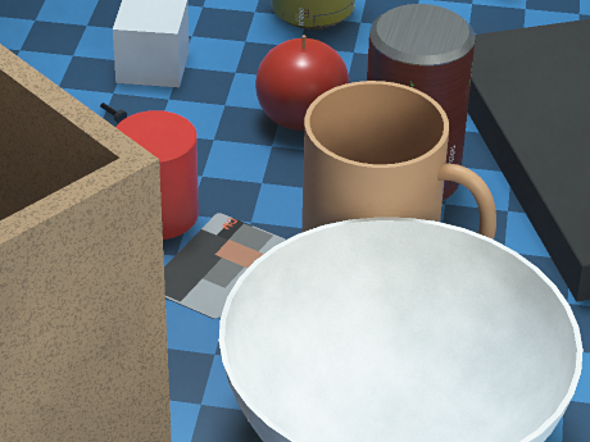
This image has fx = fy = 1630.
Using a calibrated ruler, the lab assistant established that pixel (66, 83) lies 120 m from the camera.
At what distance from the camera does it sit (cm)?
Roughly 117.7 centimetres. The 120 m figure must have the wrong number or unit.
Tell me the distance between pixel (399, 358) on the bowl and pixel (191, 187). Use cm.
17.9 centimetres
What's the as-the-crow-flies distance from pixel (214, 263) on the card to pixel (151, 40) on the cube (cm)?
20.2 centimetres
